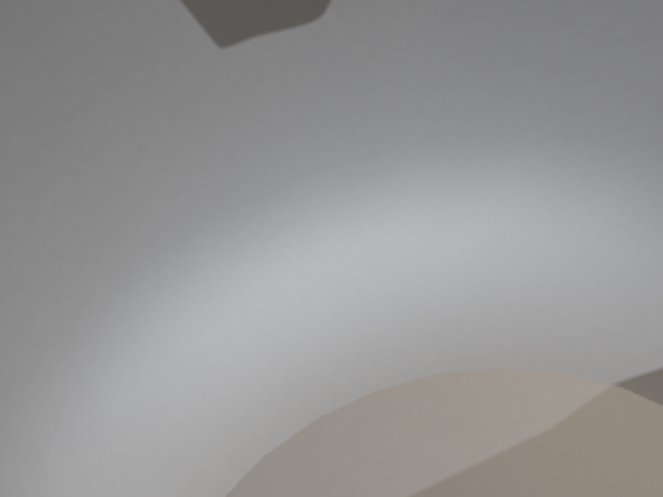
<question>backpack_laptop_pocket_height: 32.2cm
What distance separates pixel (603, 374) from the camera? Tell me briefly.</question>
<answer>Roughly 14.5cm.</answer>
